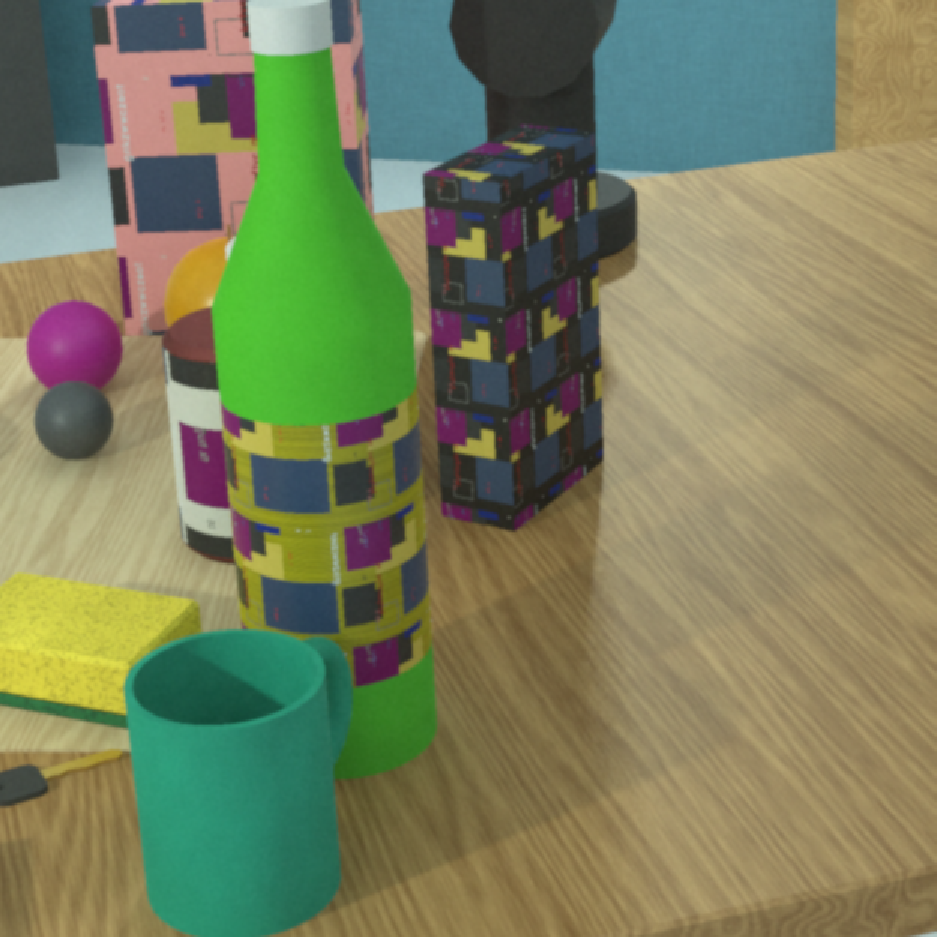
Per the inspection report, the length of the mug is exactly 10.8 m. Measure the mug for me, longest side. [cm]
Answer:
I think there's been a mix-up: it looks like 10.8 cm, not 10.8 m.
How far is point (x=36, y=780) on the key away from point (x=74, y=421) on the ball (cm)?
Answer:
31 cm
